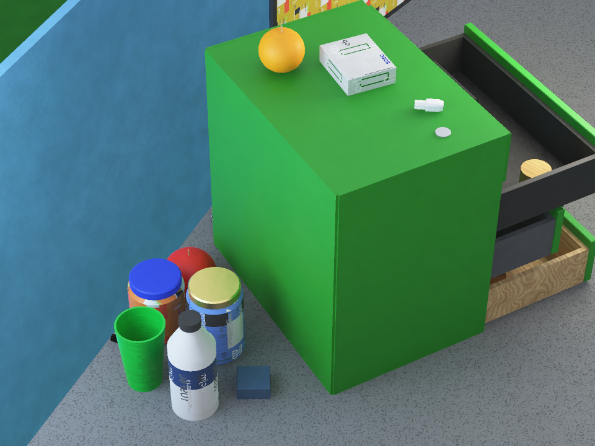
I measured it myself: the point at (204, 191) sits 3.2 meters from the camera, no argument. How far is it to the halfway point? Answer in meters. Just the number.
1.6
